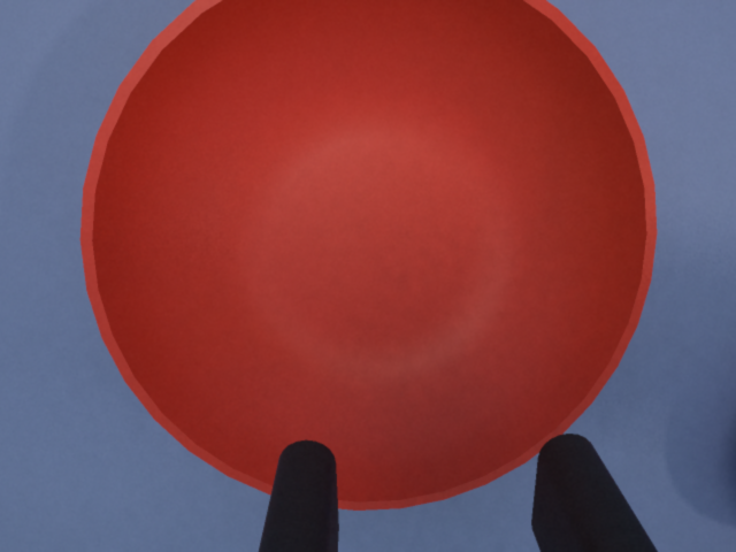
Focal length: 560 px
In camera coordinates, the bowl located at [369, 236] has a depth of 182 mm.
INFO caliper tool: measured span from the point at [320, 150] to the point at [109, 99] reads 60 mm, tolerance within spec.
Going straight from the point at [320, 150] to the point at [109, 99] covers 60 mm.
